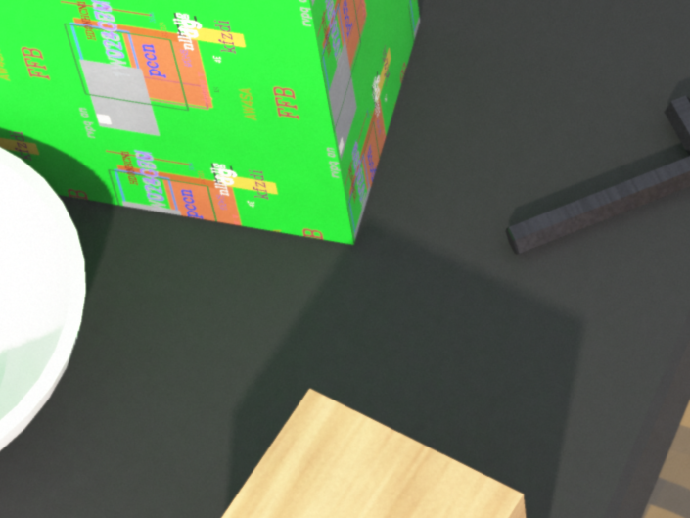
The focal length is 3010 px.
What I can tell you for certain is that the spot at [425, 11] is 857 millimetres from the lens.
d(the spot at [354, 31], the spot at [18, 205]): 104 millimetres
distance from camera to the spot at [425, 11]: 857 millimetres
